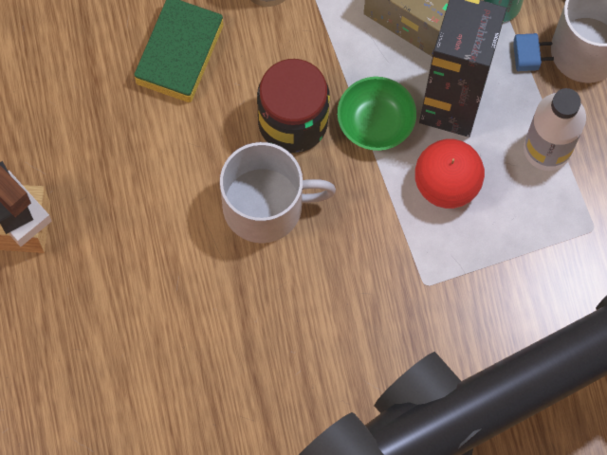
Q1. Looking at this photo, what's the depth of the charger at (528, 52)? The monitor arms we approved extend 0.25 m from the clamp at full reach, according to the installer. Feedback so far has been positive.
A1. 2.04 m

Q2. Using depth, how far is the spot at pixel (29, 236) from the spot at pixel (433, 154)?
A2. 0.45 m

